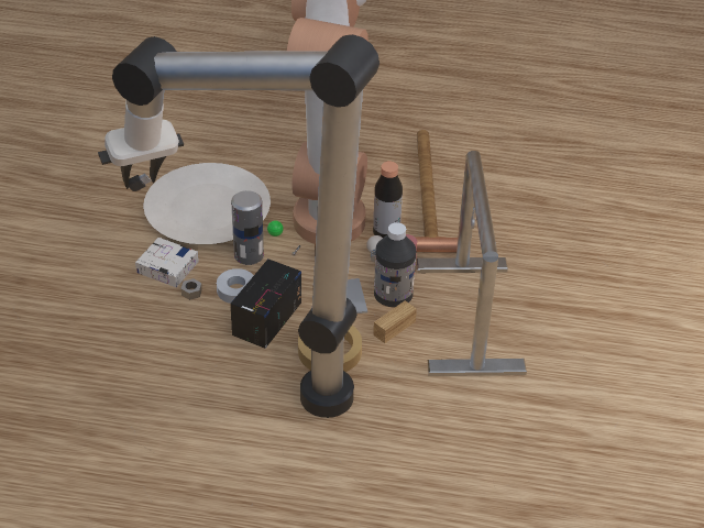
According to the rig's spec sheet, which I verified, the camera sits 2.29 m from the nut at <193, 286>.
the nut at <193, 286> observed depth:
2.29 m
